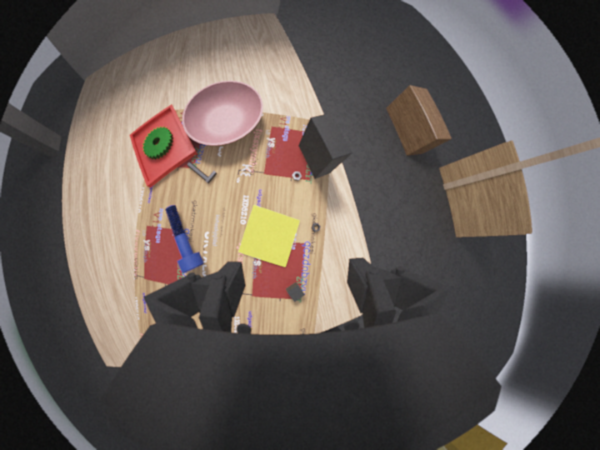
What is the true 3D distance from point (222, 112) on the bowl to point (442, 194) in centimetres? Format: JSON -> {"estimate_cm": 176.4}
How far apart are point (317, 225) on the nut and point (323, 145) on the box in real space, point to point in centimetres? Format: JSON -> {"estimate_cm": 12.7}
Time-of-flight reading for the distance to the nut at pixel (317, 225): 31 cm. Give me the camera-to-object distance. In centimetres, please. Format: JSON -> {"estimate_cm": 31}
